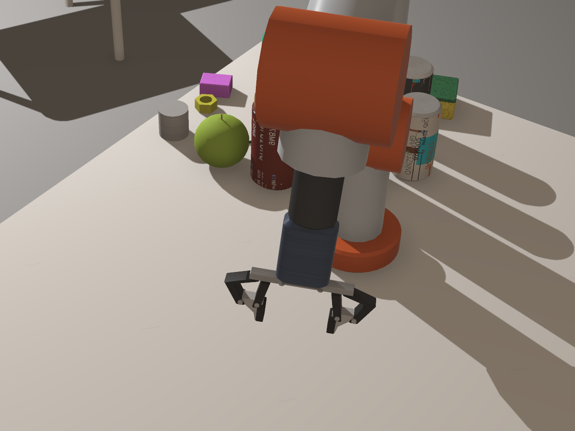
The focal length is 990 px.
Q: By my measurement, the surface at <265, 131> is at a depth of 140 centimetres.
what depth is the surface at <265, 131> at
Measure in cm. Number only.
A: 140
